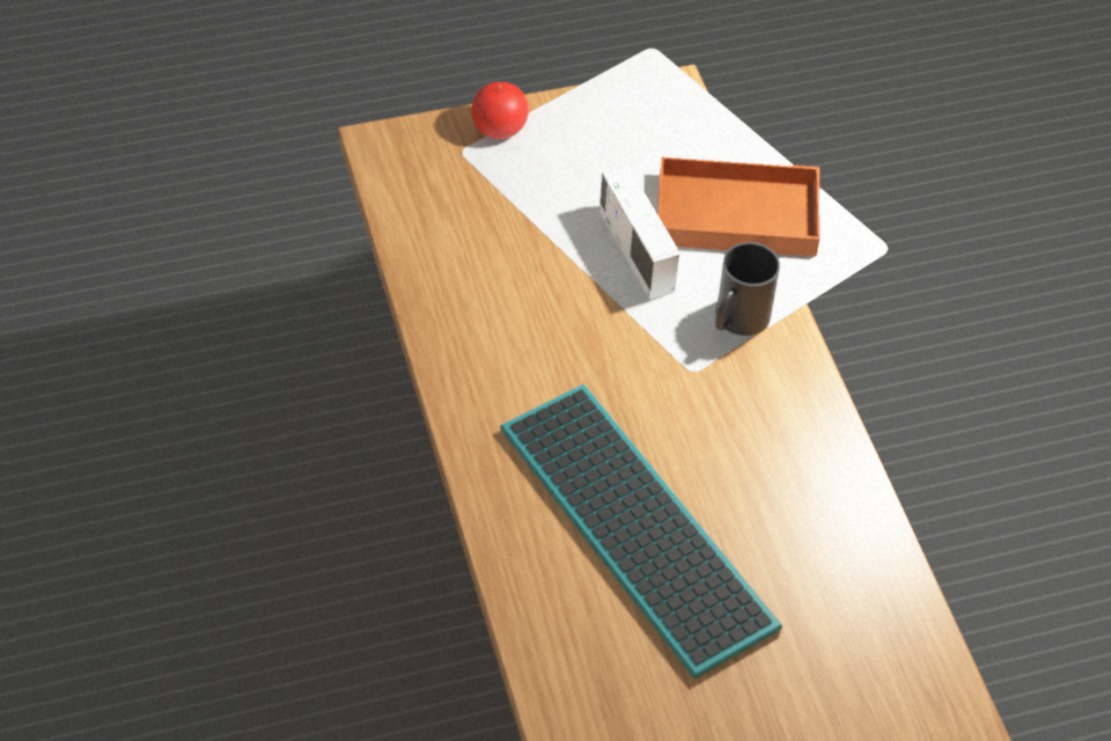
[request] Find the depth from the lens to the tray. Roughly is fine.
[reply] About 2.9 meters
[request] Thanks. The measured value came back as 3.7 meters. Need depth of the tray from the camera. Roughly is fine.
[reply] 3.7 meters
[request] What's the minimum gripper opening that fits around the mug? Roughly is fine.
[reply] About 0.1 meters
